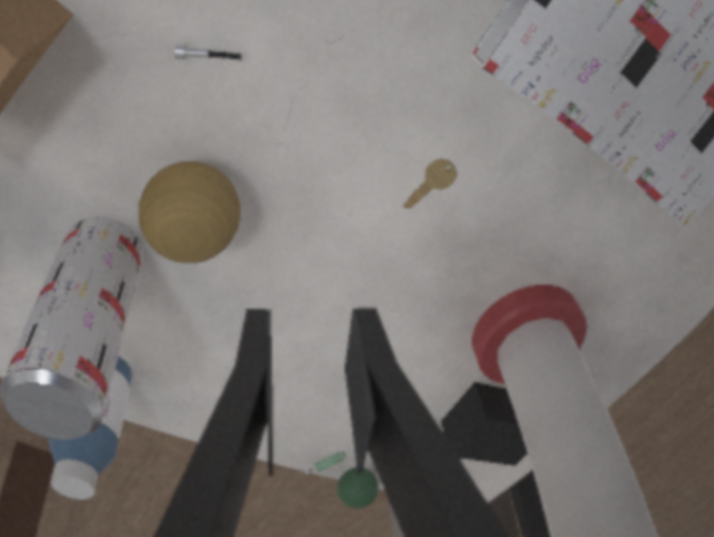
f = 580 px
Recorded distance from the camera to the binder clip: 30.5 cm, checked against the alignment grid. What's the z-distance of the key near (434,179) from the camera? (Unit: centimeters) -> 34.2 cm
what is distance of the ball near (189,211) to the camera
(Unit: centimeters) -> 27.8 cm
